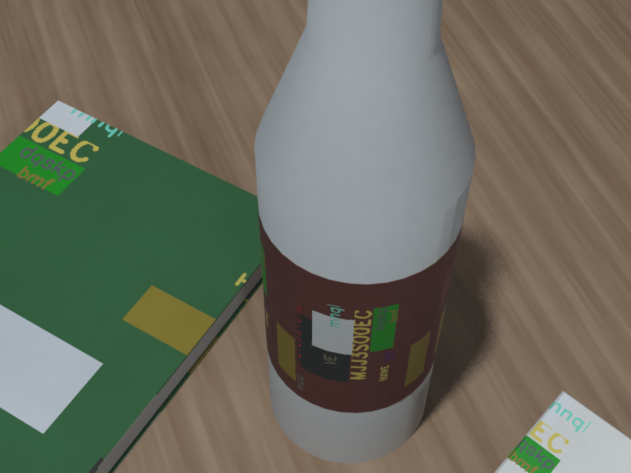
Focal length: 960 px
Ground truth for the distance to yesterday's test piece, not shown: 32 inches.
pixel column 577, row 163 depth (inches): 17.5
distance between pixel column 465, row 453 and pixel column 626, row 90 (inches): 8.5
